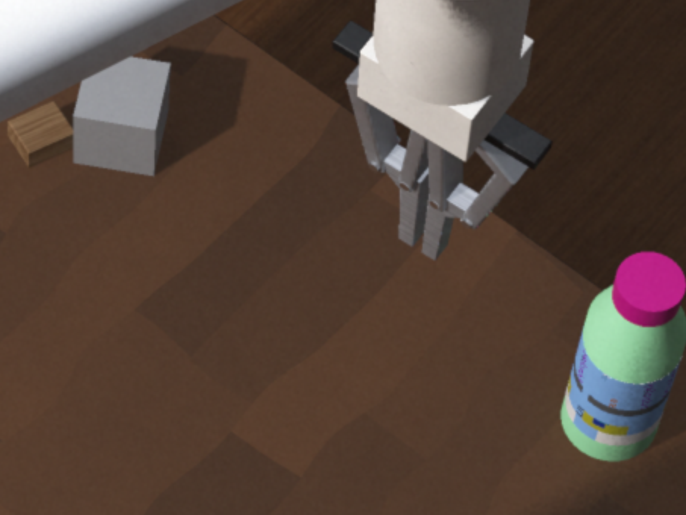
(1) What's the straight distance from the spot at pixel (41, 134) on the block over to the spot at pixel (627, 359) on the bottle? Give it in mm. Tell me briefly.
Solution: Looks like 313 millimetres.
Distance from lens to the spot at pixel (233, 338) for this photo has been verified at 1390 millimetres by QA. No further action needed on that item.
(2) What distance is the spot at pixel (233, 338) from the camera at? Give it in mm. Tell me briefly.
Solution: 1390 millimetres, going by the figure you gave.
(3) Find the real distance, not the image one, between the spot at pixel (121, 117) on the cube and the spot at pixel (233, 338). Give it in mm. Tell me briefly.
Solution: Straight line: 117 millimetres.
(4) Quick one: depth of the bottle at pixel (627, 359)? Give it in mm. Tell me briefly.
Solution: 1297 millimetres.
